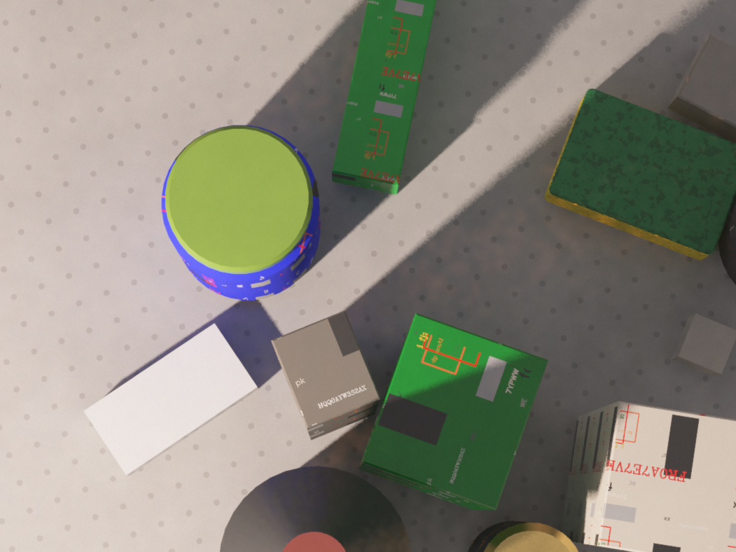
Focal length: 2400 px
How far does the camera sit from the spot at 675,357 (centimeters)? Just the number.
132
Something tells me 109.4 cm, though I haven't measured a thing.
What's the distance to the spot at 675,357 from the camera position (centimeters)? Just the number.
132
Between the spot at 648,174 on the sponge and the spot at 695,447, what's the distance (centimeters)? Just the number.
22.1
